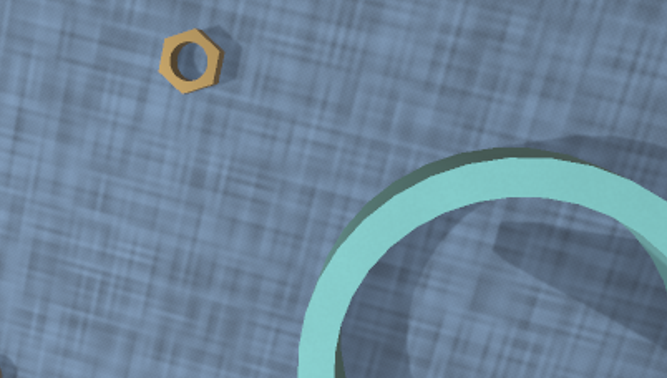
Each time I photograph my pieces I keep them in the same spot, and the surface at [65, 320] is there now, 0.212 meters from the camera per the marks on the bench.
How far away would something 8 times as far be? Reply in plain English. That would be 1.696 meters.
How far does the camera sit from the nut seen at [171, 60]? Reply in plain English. Depth: 0.197 meters.
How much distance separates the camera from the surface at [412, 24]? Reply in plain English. 0.197 meters from the camera.
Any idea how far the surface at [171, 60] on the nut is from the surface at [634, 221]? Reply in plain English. 0.104 meters
